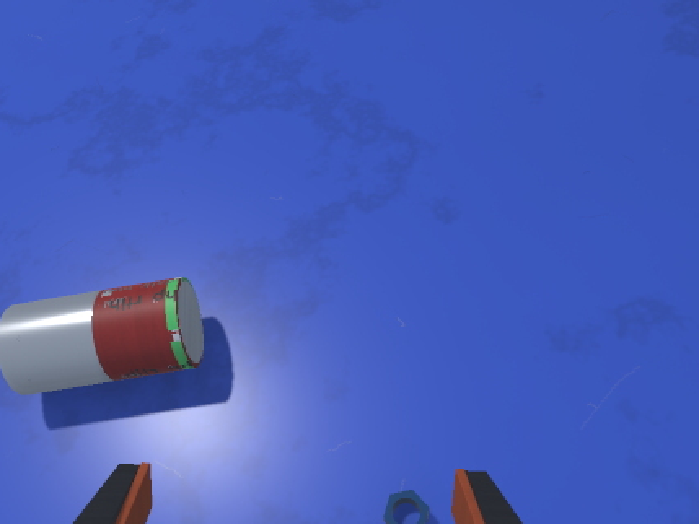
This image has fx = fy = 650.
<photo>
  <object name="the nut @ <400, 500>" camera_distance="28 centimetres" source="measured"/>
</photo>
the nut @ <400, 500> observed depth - 28 centimetres
